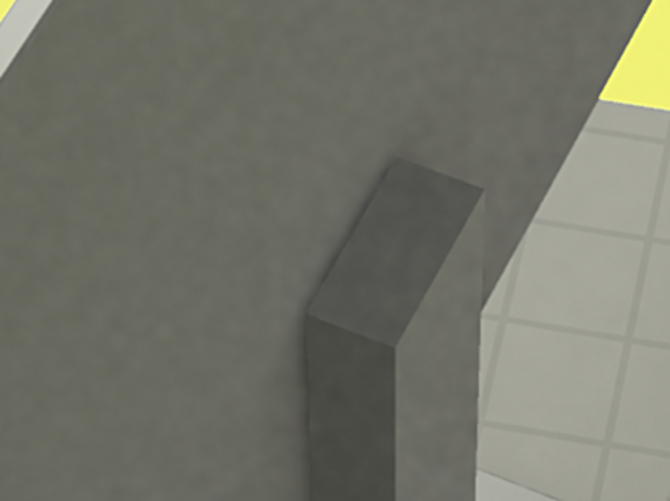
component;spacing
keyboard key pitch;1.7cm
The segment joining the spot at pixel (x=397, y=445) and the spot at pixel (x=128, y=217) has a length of 20cm.
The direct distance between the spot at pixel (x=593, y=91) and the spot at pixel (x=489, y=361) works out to 14.1cm.
